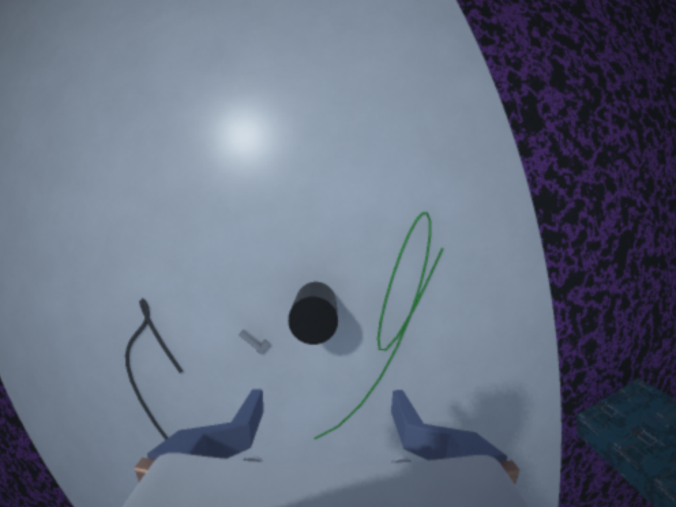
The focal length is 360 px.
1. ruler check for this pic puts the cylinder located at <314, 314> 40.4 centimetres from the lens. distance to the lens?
40.4 centimetres
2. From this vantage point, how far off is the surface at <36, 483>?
approximately 170.5 centimetres
